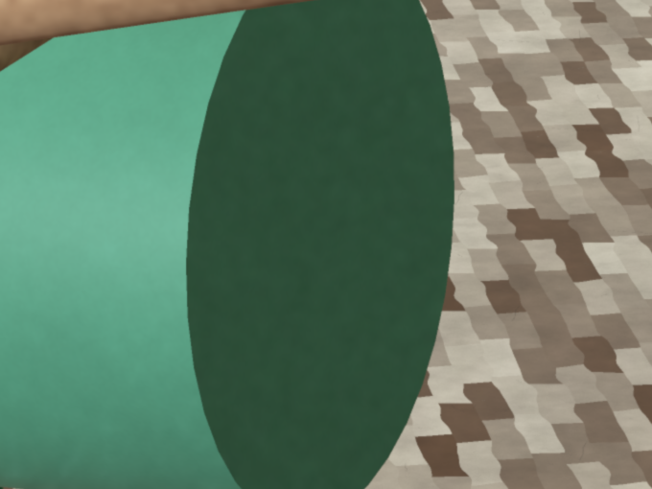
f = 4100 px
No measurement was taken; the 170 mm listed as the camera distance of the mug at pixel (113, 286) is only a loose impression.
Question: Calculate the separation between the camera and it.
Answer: 549 mm, roughly.

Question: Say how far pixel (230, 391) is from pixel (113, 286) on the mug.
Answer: Roughly 23 mm.

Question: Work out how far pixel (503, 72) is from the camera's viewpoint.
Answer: Maybe 4280 mm.

